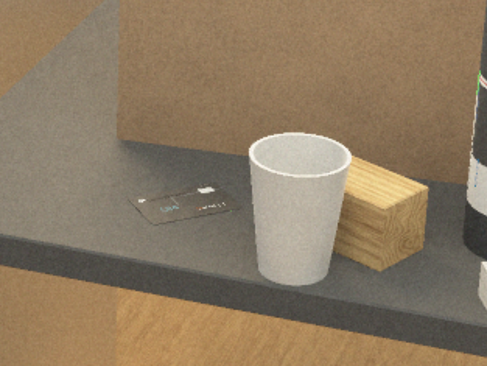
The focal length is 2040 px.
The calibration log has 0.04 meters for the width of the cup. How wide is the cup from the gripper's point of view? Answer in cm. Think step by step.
Real size = 4.0 cm (as stated)
So the width is 4.0 cm.
